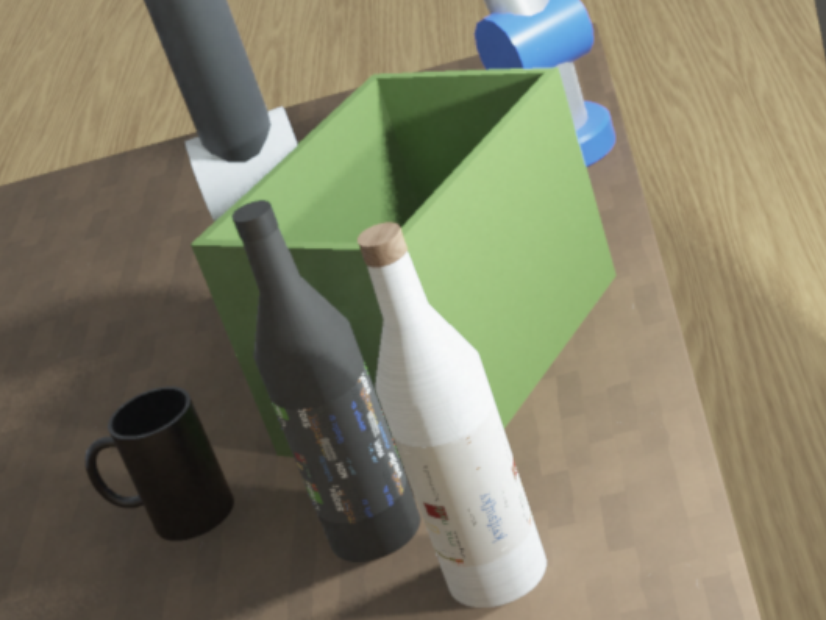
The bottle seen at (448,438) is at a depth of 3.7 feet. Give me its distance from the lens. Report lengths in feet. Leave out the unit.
3.7
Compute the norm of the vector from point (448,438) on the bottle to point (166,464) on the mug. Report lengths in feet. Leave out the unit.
1
